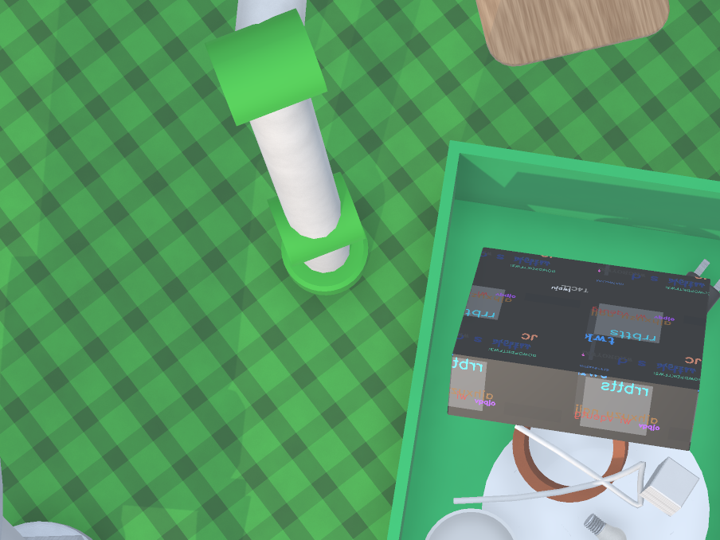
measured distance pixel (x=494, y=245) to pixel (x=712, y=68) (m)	0.26
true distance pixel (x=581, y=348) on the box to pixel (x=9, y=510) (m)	0.56
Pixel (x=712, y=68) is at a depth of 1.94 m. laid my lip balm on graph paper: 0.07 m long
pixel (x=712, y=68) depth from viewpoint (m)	1.94
